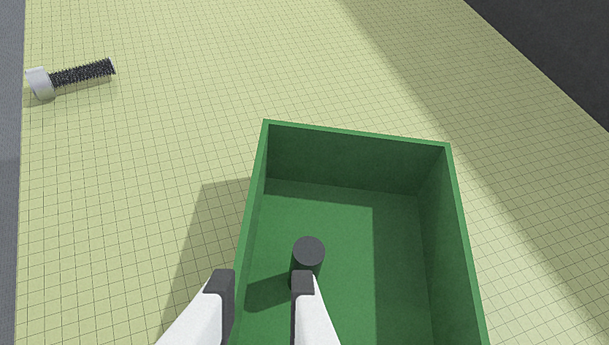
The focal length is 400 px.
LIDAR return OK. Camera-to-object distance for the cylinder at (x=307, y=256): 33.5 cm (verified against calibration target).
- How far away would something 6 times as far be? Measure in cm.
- 201 cm
